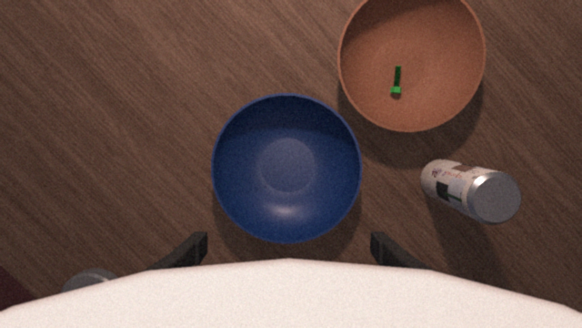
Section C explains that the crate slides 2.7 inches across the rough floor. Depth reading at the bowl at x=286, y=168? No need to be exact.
Its depth is about 18 inches.

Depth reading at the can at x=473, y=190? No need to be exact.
Approximately 12 inches.

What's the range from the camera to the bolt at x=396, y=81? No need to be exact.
Roughly 17 inches.

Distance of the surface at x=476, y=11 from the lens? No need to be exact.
Somewhere near 17 inches.

